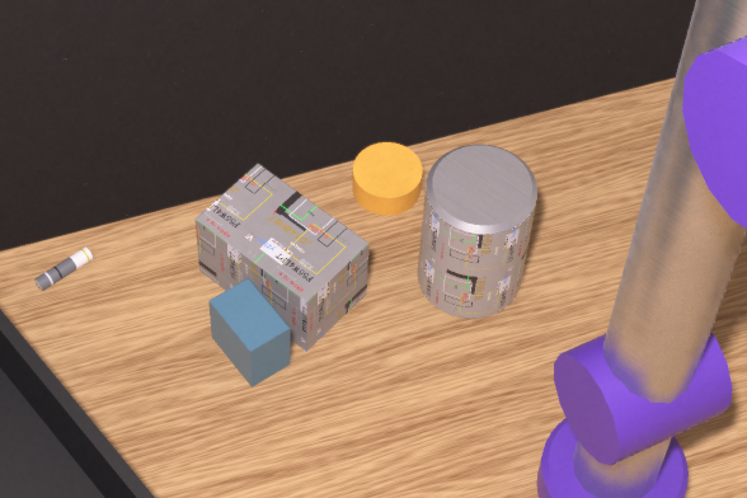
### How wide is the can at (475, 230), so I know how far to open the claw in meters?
0.072 m

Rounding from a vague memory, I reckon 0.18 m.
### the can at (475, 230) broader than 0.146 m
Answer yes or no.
No

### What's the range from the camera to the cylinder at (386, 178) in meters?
1.313 m

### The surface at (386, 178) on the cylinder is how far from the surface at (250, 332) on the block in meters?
0.179 m

